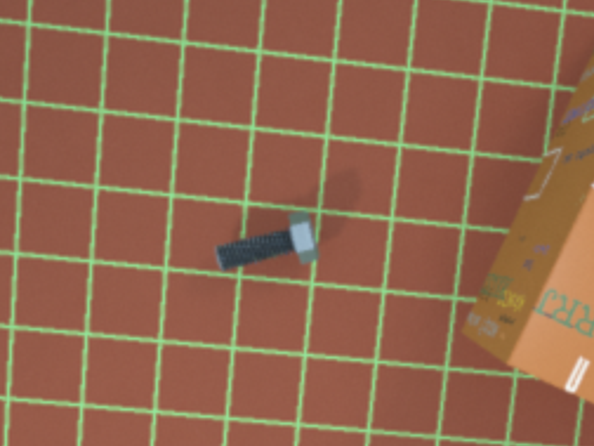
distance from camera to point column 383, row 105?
Its depth is about 340 mm.

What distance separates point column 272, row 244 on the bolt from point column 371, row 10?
Around 144 mm, point to point.

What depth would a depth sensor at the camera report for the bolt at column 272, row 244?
It's about 323 mm away.

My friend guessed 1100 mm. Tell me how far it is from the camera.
Close to 323 mm.

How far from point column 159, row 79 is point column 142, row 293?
Somewhere around 122 mm.

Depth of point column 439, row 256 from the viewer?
336 mm from the camera.

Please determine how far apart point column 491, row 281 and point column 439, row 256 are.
About 34 mm.

